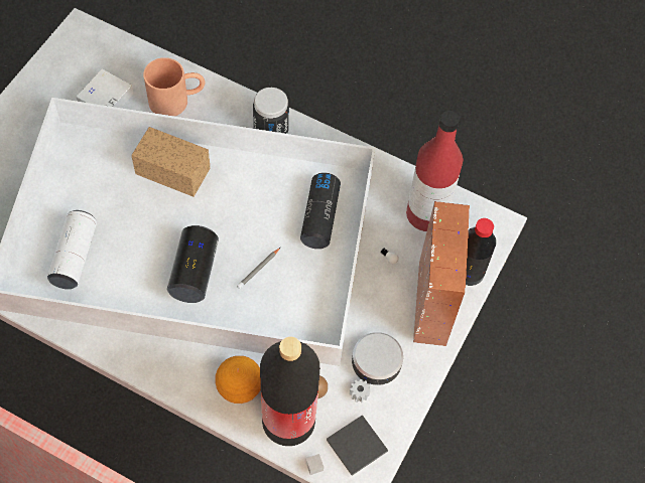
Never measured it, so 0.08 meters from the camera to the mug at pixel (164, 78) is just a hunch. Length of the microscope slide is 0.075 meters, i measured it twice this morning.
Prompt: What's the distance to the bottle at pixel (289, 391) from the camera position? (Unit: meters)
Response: 1.53

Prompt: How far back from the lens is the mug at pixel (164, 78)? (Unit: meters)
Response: 2.05

